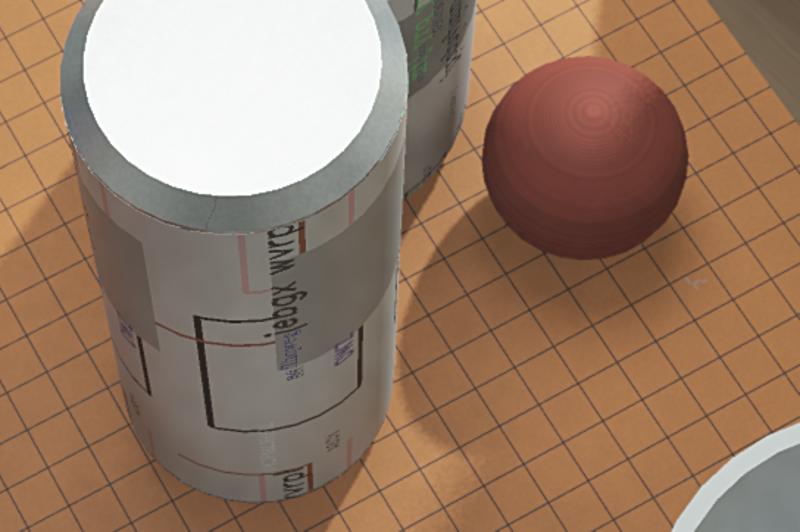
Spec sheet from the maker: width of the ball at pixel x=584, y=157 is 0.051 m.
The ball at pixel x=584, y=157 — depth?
0.641 m.

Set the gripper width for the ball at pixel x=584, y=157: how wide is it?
0.051 m.

